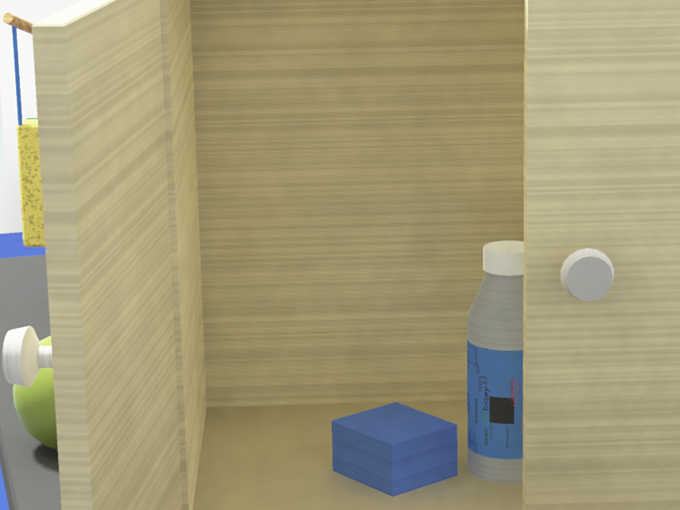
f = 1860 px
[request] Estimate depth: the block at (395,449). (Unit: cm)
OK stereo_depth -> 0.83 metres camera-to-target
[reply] From what you told me, 83 centimetres.
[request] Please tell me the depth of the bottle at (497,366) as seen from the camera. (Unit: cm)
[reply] 83.4 centimetres from the camera.
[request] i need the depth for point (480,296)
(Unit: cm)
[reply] Depth: 83.9 centimetres.
